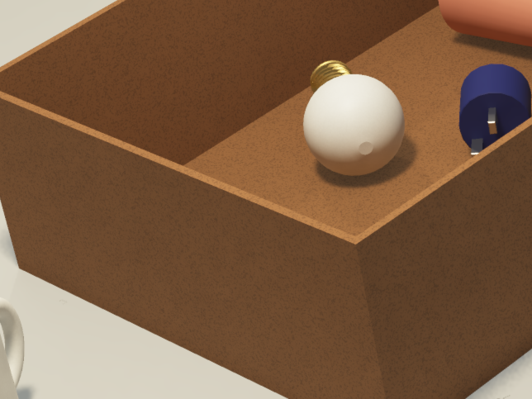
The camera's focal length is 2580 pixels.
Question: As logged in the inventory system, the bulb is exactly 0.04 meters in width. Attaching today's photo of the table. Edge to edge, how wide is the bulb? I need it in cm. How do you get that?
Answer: True size ≈ 4.0 cm, as given
So the width is 4.0 cm.
